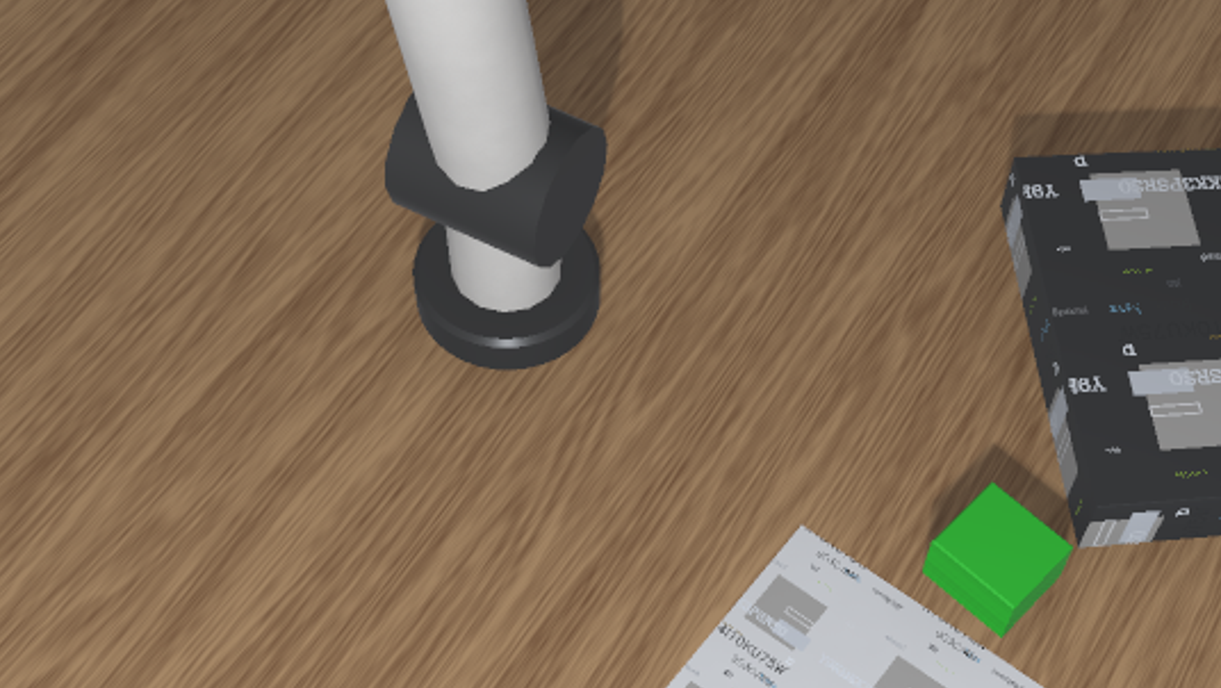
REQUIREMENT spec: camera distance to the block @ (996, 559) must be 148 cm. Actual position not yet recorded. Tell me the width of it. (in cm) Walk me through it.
Depth: about 116.7 cm
Edges: (953, 522), (1039, 594)
Apparent size = sqrt((1039 - 953)^2 + (594 - 522)^2) = 112 px
Focal length: about 1870 px
Actual size = depth * apparent size / focal length = 116.7 * 112 / 1870 = 7.0 cm
